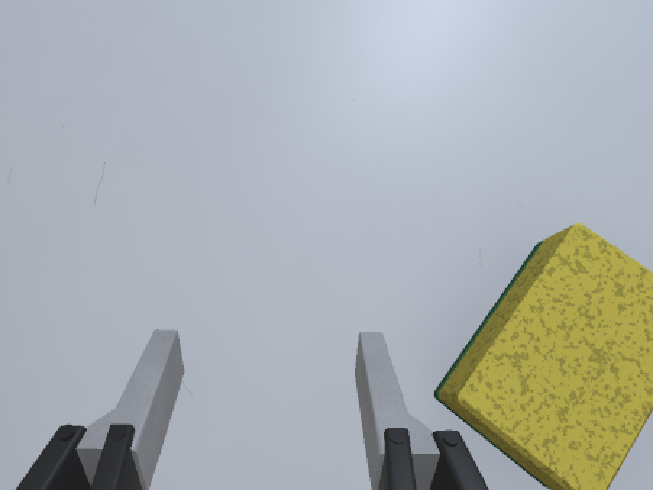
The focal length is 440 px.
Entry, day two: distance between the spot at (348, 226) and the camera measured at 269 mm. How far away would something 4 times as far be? 1076 mm
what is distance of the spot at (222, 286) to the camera 253 mm
